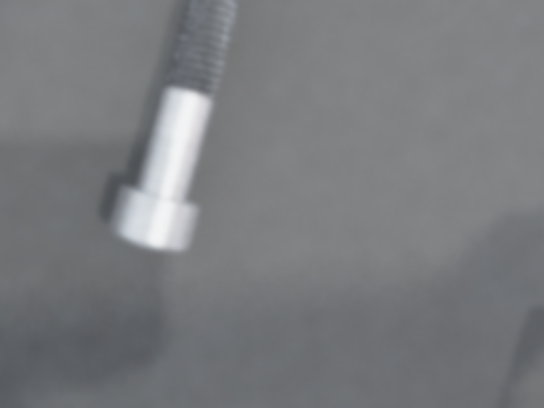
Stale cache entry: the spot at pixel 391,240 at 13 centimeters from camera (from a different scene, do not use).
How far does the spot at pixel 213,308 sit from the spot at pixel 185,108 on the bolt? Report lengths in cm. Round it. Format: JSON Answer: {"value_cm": 3}
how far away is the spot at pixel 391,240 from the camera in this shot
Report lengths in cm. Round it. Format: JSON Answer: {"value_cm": 12}
